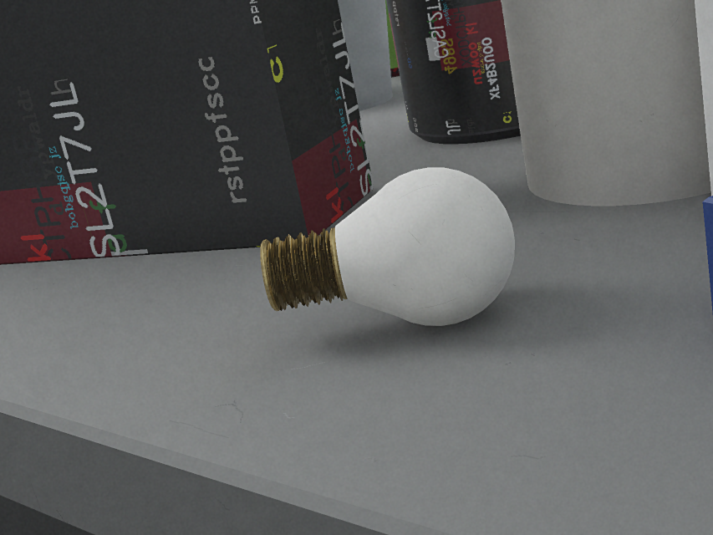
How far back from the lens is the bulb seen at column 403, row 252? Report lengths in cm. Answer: 21.3
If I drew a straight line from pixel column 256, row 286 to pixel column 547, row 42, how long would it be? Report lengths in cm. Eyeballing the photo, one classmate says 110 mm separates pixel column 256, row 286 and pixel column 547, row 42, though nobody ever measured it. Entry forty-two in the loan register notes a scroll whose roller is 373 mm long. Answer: 10.5
